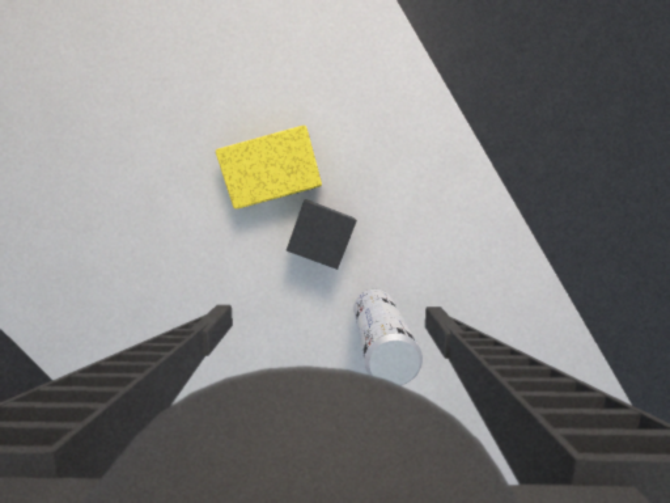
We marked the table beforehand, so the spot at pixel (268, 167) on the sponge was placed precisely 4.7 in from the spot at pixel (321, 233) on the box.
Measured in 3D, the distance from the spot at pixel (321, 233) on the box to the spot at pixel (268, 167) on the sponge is 4.7 in.
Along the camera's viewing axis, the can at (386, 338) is 13.7 in out.
